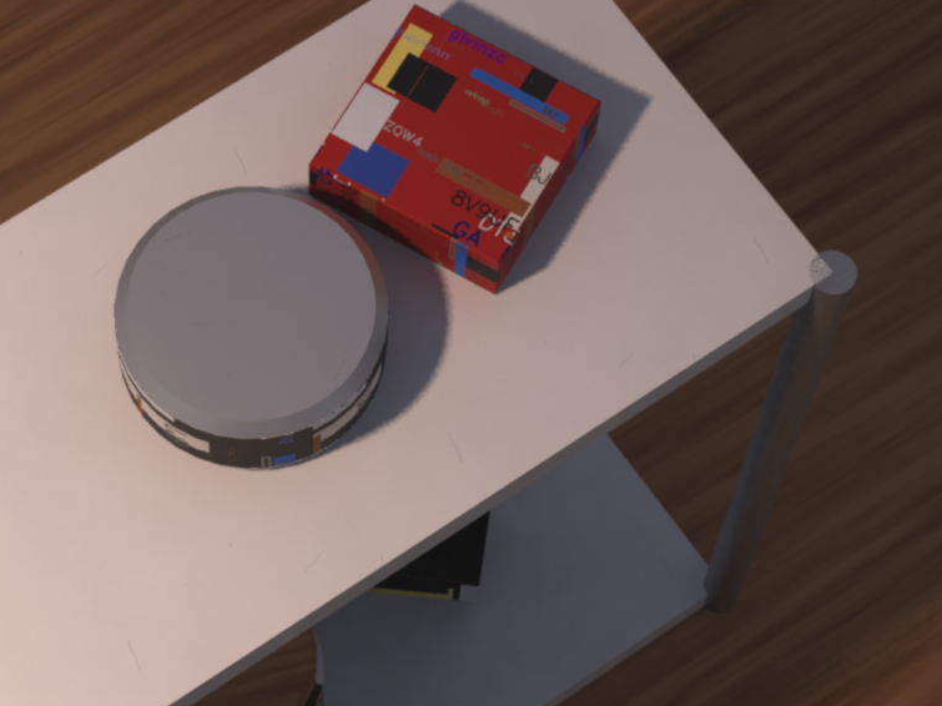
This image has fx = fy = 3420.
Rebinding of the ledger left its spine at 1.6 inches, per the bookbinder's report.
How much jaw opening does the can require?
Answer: I'd estimate 3.3 inches.
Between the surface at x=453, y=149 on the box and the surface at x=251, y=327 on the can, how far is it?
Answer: Approximately 3.6 inches.
